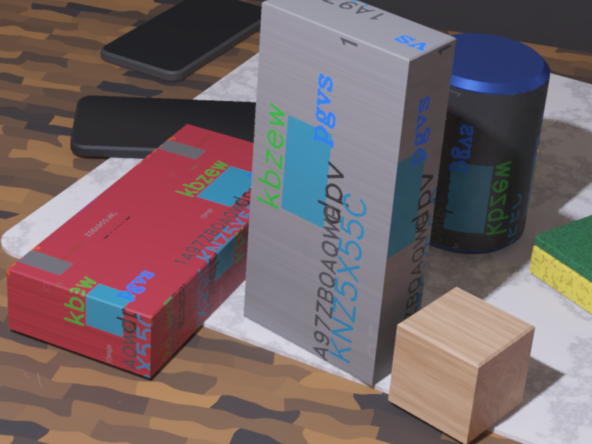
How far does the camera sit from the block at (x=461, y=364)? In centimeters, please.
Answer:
roughly 70.9 centimeters
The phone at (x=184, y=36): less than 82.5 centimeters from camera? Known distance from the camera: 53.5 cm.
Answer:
yep
